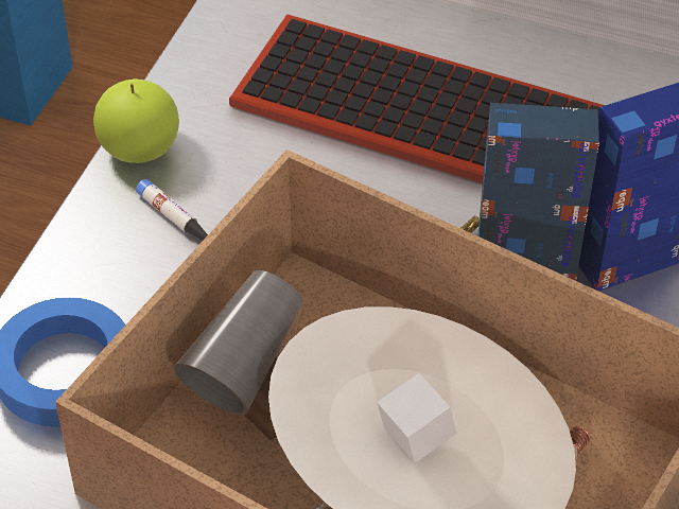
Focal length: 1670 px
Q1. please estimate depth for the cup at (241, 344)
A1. 125.1 cm.

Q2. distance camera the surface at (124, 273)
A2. 142.8 cm.

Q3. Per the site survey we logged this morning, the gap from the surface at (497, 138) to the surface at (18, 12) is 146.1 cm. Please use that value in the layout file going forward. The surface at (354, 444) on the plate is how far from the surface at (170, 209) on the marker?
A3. 33.5 cm.

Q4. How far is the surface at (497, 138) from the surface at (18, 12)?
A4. 146.1 cm.

